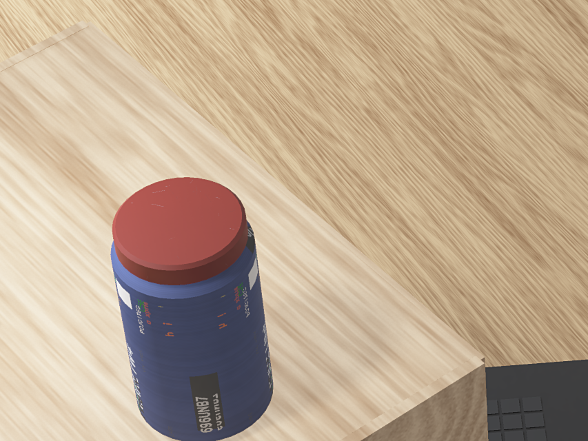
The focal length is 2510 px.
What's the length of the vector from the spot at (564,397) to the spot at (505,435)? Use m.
Measured point to point, the spot at (564,397) and the spot at (505,435) are 0.07 meters apart.
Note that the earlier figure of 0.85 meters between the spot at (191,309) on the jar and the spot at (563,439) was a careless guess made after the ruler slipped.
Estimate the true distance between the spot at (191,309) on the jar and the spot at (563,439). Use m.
A straight line from the spot at (191,309) on the jar to the spot at (563,439) would be 0.89 meters long.
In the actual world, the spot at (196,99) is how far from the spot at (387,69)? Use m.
Between the spot at (196,99) and the spot at (387,69), the distance is 0.2 meters.
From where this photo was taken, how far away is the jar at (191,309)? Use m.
The jar at (191,309) sits 1.33 meters from the camera.
